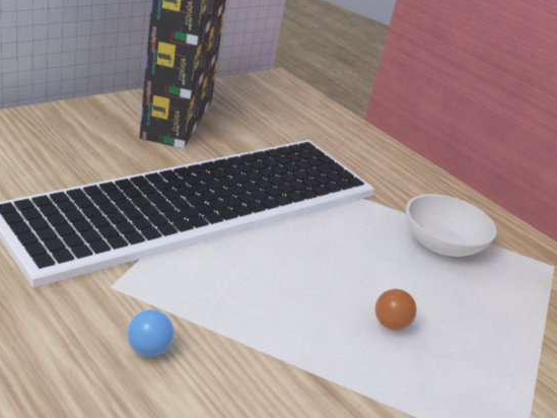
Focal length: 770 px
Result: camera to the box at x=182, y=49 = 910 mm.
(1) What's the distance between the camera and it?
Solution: 910 mm
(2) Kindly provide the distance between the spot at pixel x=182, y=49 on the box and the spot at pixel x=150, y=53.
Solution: 40 mm
